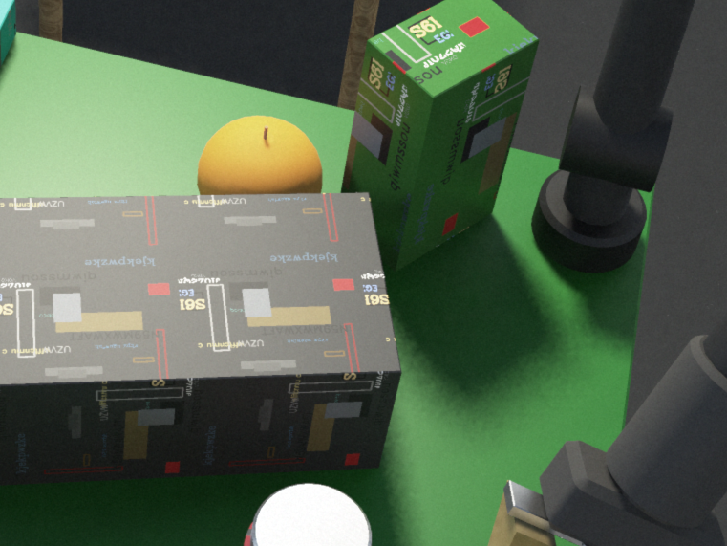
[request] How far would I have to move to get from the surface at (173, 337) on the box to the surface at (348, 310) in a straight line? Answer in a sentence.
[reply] My estimate is 10.4 cm.
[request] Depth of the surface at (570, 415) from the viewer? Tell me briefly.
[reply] Roughly 116.5 cm.
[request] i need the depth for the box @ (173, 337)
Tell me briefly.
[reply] 103.9 cm from the camera.
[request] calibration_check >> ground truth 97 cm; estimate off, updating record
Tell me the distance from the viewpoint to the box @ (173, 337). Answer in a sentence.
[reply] That's 97 cm.
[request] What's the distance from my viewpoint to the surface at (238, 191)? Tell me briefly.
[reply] Depth: 109.3 cm.
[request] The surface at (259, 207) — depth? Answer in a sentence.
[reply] The depth is 103.6 cm.
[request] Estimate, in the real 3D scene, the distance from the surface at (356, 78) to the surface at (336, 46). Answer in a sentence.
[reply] It comes to 16.2 cm.
